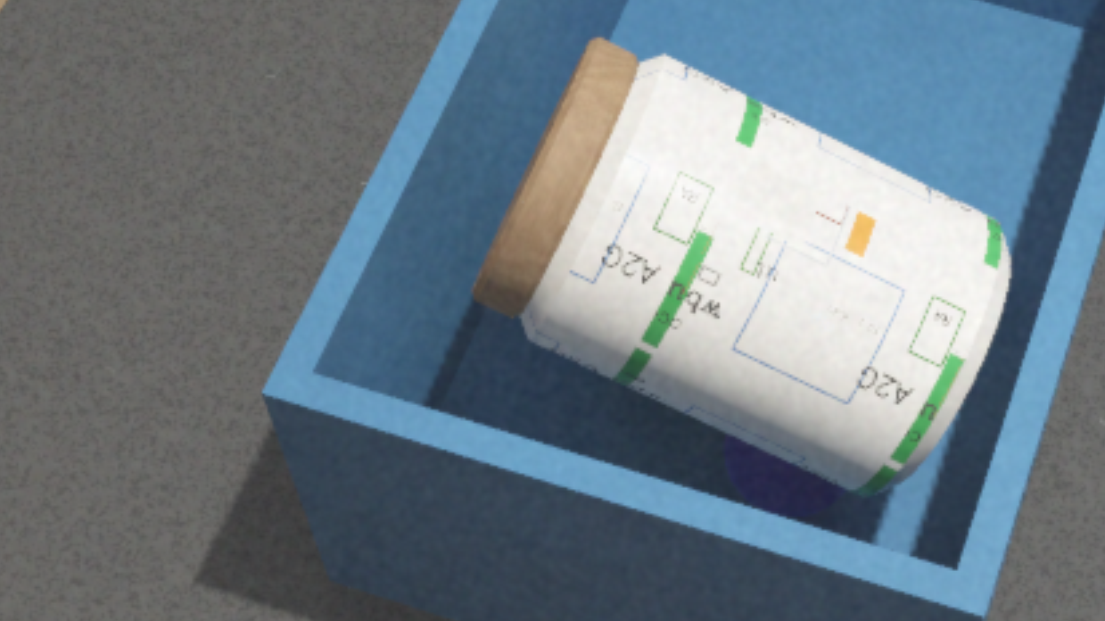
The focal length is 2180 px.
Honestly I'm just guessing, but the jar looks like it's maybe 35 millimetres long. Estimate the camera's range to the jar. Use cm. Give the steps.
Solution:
Actual size ≈ 13.0 cm
Edges: (530, 165), (972, 381)
Size in the image = √((972 - 530)² + (381 - 165)²) = 492 px
Distance from the camera = focal length · actual size / size in the image = 2180 · 13.0 / 492 = 57.6 cm
